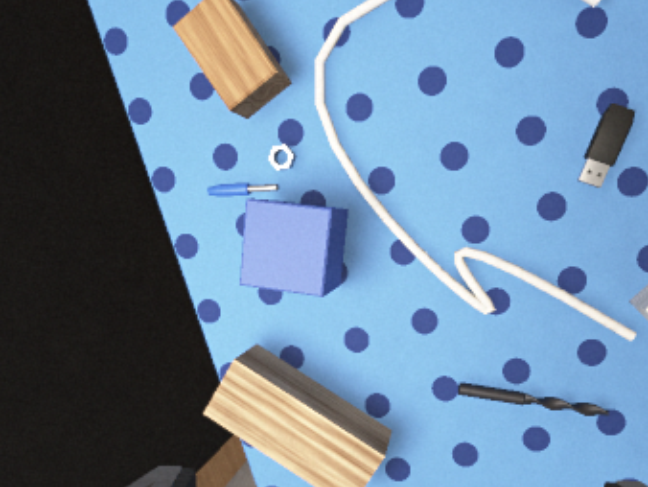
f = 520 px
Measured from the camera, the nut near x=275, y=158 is 311 mm away.
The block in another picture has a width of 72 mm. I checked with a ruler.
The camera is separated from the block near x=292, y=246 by 268 mm.
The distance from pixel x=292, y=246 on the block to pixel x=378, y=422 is 124 mm.
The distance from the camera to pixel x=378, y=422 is 307 mm.
